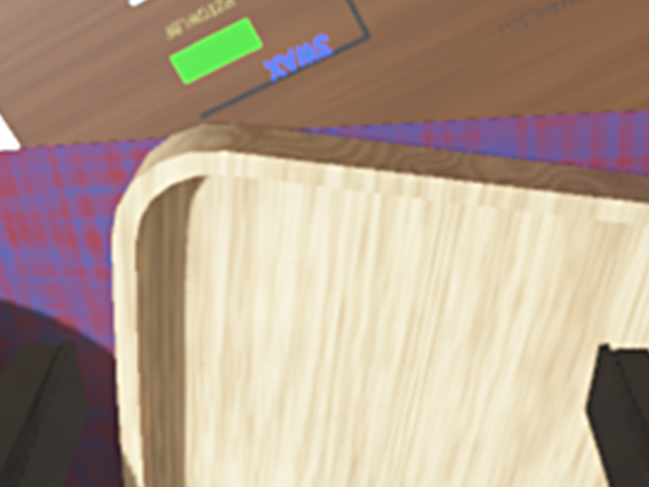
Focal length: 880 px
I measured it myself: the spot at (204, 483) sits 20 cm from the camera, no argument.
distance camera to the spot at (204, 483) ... 20 cm
